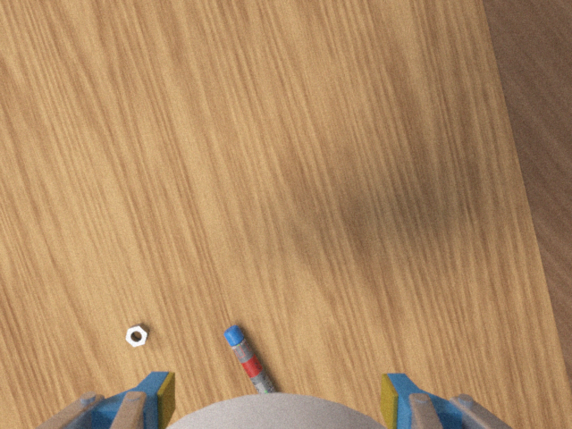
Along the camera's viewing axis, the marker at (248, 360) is 24.6 centimetres out.
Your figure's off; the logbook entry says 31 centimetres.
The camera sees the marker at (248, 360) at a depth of 31 centimetres.
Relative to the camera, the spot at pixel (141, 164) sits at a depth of 30.7 centimetres.
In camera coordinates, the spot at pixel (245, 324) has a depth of 32.1 centimetres.
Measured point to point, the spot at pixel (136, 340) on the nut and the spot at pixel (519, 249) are 34.9 centimetres apart.
